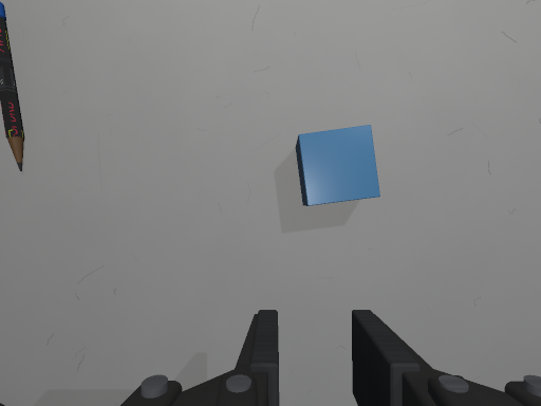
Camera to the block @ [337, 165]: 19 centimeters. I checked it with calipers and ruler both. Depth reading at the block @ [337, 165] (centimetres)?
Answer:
19 centimeters.
